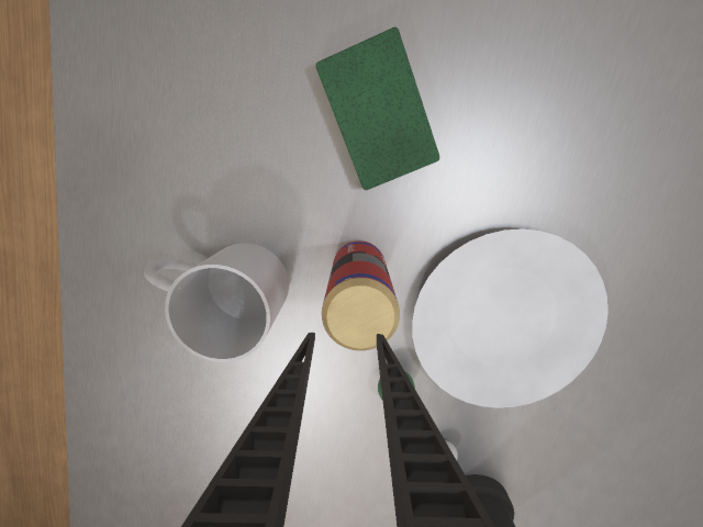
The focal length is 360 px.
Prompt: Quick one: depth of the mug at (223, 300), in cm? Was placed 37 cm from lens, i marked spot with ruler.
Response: 37 cm.

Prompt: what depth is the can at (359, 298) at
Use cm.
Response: 23 cm.

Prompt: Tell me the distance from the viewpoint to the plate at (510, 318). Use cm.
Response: 37.1 cm.

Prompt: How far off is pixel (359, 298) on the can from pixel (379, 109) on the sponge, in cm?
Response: 16.7 cm.

